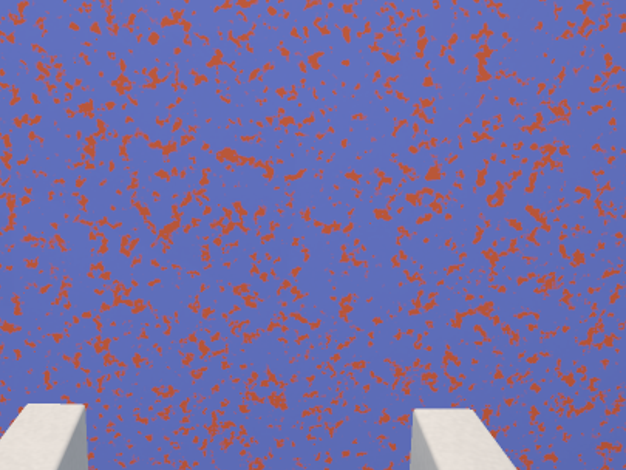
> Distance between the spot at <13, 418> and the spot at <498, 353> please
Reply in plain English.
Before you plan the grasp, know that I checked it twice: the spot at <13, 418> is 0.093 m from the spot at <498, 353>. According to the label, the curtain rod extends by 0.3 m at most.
0.093 m
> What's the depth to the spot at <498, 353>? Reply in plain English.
0.149 m from the camera.
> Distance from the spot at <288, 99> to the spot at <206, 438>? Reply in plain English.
Straight line: 0.067 m.
